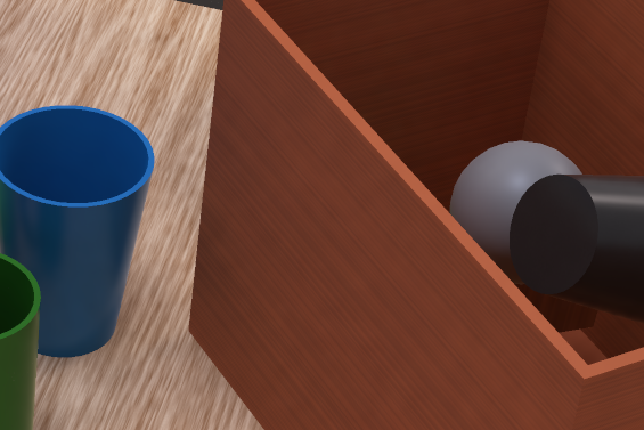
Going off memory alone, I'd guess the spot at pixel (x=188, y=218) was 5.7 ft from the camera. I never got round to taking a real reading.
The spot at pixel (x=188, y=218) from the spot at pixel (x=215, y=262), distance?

~0.4 ft.

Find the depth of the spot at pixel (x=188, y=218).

~4.8 ft.

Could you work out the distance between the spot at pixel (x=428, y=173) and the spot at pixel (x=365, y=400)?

~0.7 ft.

